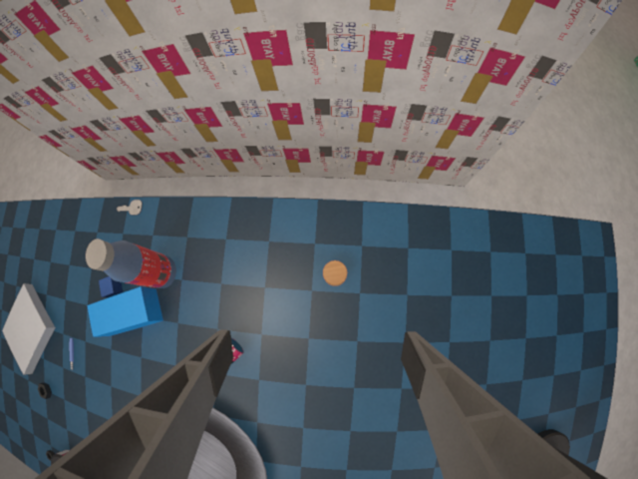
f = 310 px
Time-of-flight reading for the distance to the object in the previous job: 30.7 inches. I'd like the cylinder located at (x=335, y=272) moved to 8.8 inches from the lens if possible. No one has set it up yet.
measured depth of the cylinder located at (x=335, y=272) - 13.8 inches
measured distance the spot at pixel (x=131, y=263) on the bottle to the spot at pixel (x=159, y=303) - 4.3 inches
